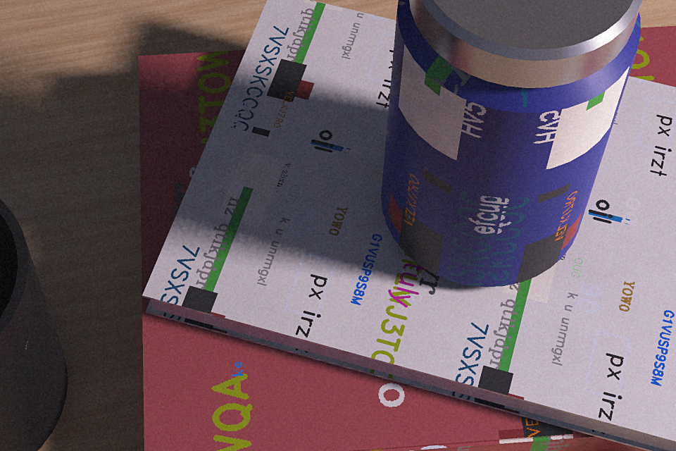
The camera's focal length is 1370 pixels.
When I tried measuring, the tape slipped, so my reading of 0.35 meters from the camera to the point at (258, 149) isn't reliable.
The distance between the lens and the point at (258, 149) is 0.46 meters.
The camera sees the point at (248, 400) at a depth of 0.43 meters.
